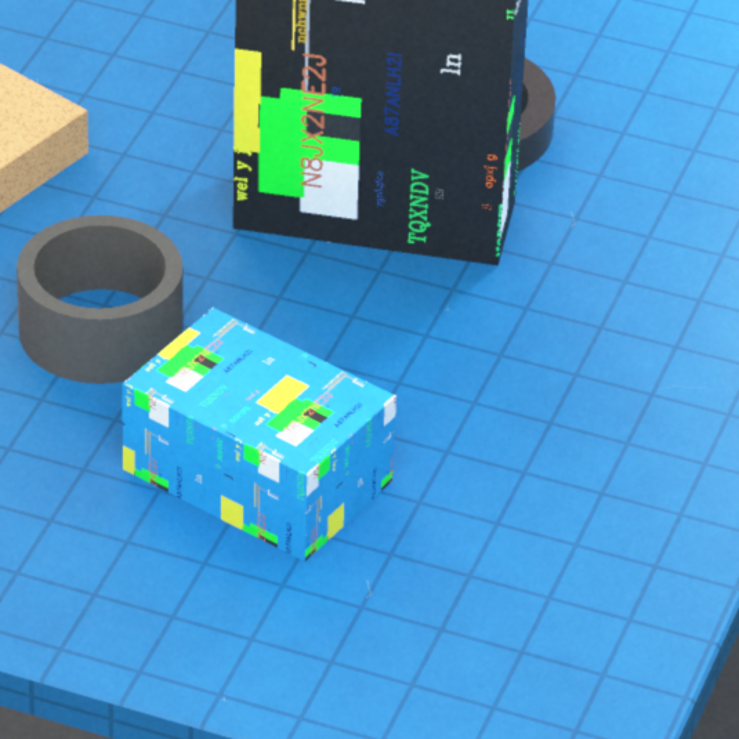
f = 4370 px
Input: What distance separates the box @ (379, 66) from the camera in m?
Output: roughly 2.52 m
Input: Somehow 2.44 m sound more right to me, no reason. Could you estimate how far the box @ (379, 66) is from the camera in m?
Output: roughly 2.52 m
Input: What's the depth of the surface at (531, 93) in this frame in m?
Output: roughly 2.69 m
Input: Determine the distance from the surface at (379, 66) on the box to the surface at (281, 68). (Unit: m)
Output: roughly 0.06 m
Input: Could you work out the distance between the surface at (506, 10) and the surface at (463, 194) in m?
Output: roughly 0.14 m
